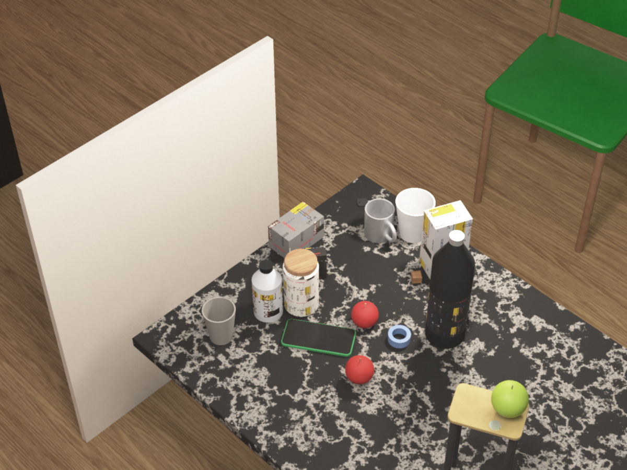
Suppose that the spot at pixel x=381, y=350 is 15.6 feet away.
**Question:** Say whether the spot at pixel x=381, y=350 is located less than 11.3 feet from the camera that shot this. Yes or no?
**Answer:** no

